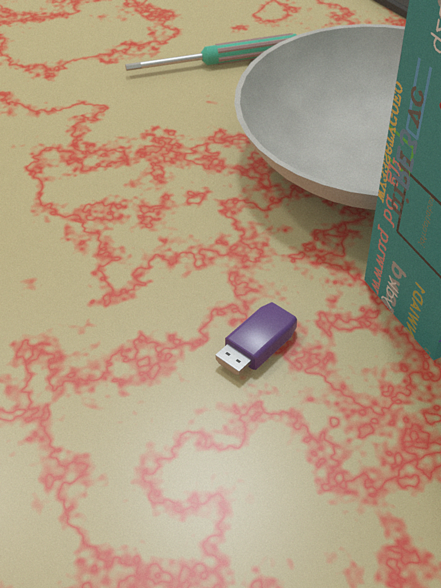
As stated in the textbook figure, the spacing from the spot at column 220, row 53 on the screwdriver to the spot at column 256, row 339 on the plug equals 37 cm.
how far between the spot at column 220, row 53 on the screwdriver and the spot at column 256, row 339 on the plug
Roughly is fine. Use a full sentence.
The straight-line distance between the spot at column 220, row 53 on the screwdriver and the spot at column 256, row 339 on the plug is 37 cm.

